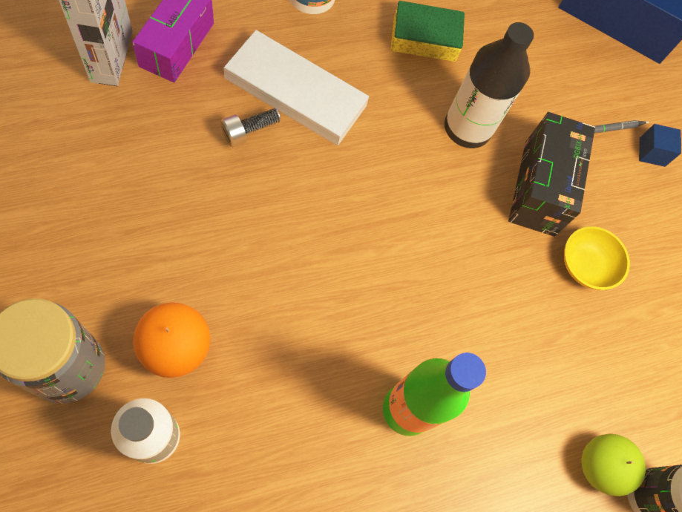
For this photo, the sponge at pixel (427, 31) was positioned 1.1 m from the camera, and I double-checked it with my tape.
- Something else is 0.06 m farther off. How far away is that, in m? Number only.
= 1.16
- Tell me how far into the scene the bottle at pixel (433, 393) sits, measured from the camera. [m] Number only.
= 0.721
